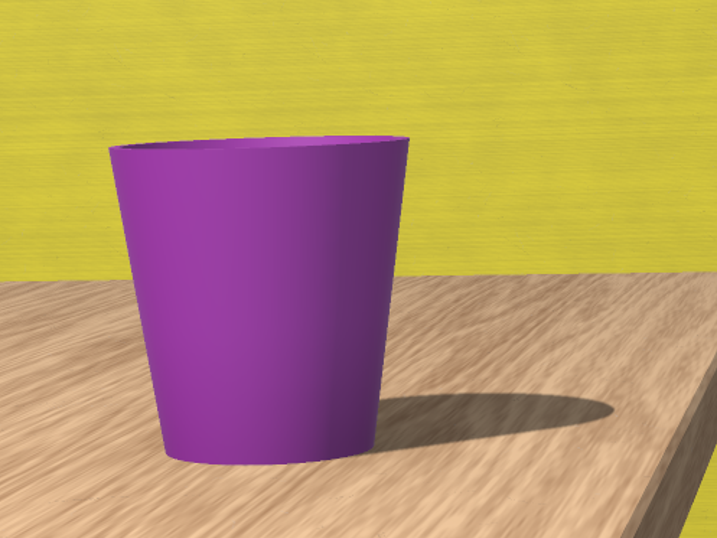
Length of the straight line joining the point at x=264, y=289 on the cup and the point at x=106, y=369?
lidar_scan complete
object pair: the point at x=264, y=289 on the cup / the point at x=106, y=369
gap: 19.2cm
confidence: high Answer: 19.2cm
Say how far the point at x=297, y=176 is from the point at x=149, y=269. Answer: about 4cm
